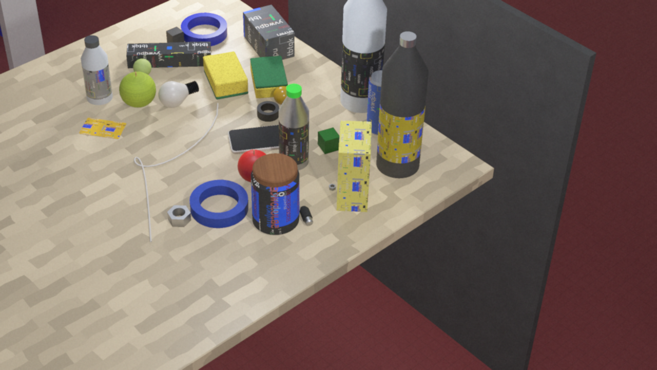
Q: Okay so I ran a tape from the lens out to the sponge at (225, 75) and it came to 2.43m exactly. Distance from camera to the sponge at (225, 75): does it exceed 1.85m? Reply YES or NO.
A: YES
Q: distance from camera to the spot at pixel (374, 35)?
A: 2.28m
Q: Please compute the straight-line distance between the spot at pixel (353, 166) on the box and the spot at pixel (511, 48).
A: 0.57m
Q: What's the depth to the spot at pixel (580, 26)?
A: 4.34m
